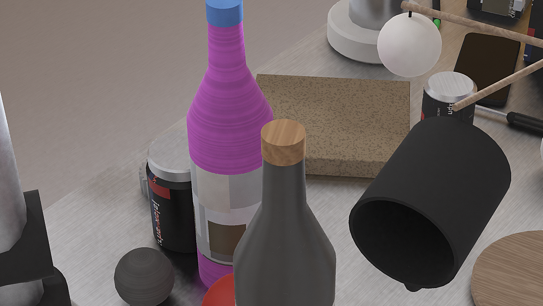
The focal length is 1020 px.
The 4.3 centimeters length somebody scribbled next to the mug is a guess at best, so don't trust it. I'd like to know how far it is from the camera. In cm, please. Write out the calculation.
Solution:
Physical span: about 11.8 cm
Edge pixels: (382, 271), (485, 132)
Apparent span = sqrt((485 - 382)^2 + (271 - 132)^2) = 173 px
Distance from the camera = focal length * physical span / apparent span = 1020 * 11.8 / 173 = 69.6 cm
